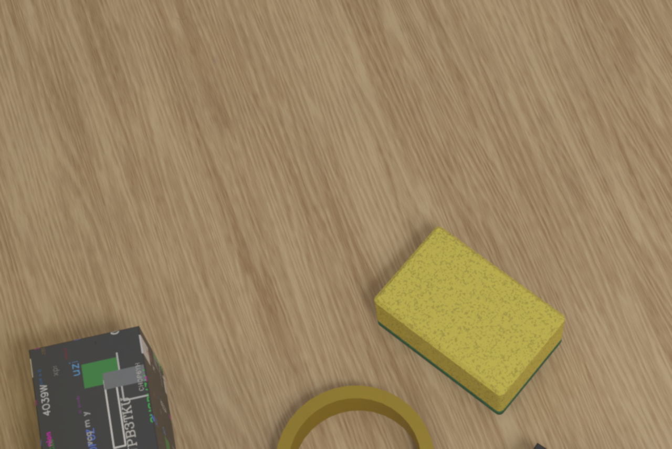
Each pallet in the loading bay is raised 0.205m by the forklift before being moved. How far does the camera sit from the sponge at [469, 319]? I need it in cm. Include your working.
Actual size ~ 10.0 cm
Opposite edges: (401, 267), (538, 370)
Size in the image = sqrt((538 - 401)**2 + (370 - 267)**2) = 171 px
Focal length ~ 1570 px
Distance from the camera = focal length * actual size / size in the image = 1570 * 10.0 / 171 = 91.8 cm
